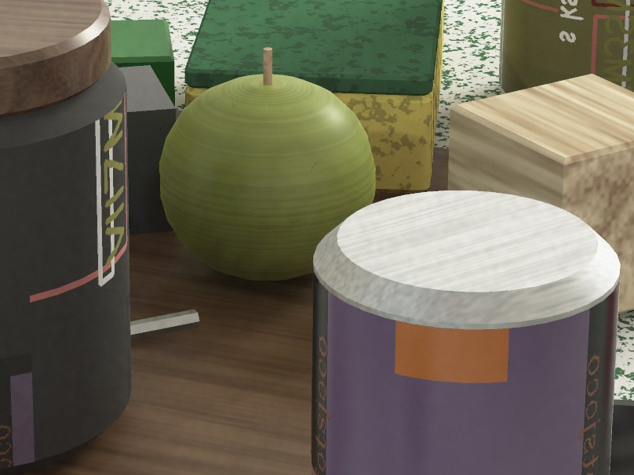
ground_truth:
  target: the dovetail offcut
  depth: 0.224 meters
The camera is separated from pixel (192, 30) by 1.016 meters.
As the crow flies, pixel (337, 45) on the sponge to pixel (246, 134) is 0.108 meters.
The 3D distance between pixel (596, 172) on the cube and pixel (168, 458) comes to 0.144 meters.
